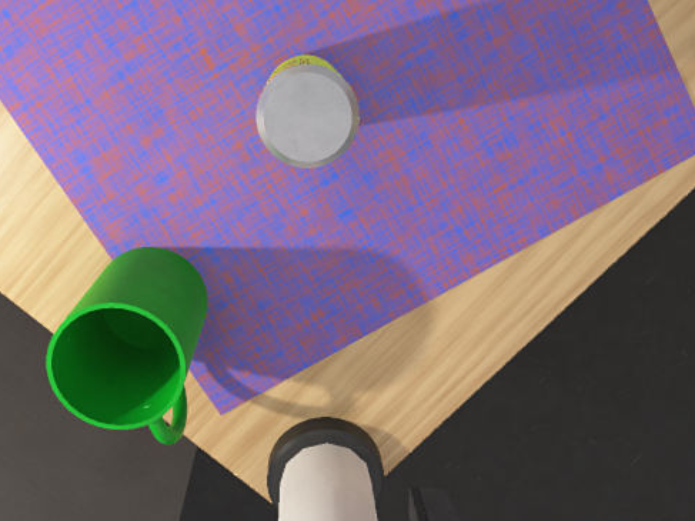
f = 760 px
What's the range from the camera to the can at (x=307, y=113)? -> Roughly 0.384 metres
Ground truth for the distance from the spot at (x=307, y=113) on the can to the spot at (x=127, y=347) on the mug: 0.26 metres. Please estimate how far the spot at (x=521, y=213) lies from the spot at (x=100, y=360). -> Roughly 0.316 metres
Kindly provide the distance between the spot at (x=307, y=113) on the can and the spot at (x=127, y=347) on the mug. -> 0.26 metres
